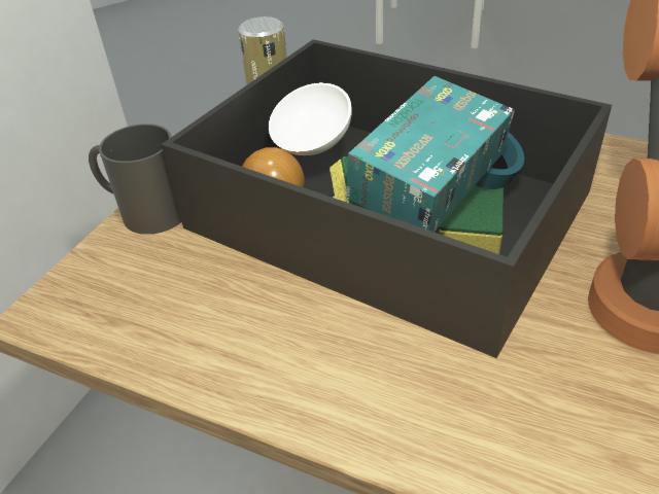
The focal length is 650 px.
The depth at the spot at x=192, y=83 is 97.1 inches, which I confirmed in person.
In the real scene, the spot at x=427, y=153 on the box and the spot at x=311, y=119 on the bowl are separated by 9.1 inches, point to point.
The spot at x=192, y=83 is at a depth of 97.1 inches.
